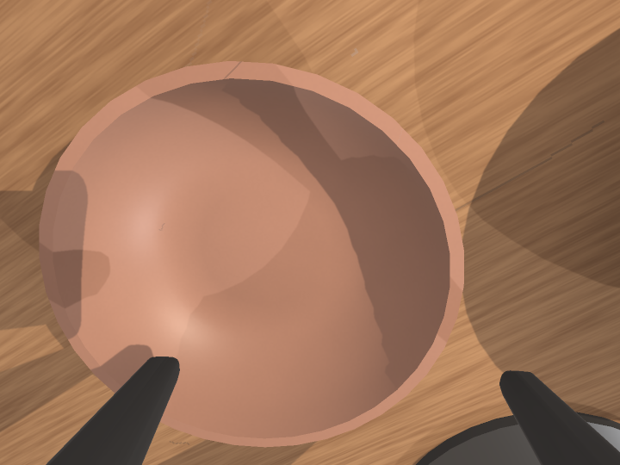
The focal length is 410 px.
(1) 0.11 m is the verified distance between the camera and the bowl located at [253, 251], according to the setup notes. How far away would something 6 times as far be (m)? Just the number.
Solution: 0.66
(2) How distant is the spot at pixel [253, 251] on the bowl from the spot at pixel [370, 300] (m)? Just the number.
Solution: 0.034
